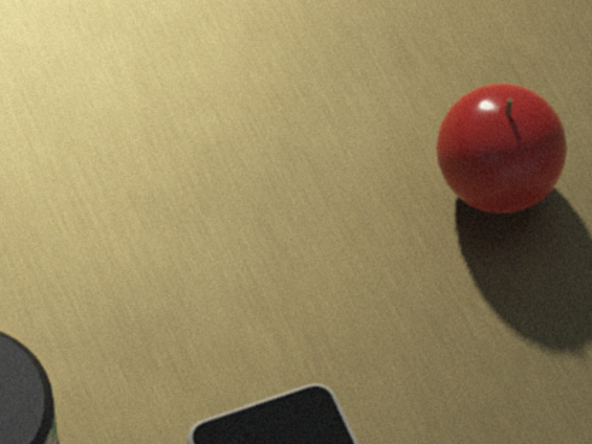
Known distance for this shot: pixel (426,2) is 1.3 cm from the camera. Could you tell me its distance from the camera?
Roughly 1.263 m. The 1.3 cm figure must have the wrong number or unit.
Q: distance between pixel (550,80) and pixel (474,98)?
approx. 0.083 m
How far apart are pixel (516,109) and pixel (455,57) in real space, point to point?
approx. 0.093 m
